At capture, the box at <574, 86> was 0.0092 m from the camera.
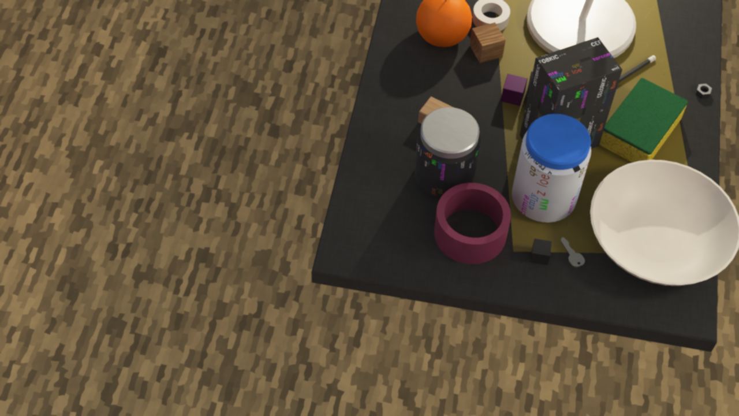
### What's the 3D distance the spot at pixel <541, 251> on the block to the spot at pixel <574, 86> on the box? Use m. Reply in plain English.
Around 0.21 m, point to point.

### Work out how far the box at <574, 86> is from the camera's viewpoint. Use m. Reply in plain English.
It looks closer to 1.41 m, so I'd double-check that 0.0092 m.

